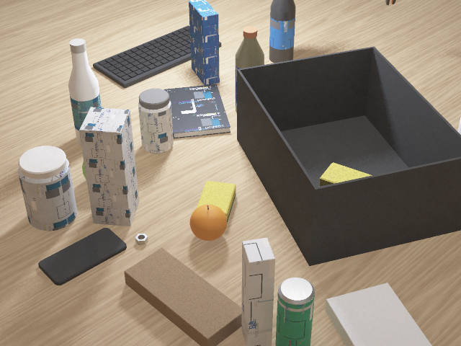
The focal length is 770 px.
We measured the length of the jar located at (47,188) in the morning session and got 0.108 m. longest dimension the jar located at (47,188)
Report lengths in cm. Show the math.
Physical size ~ 10.8 cm (your figure)
So the length is 10.8 cm.
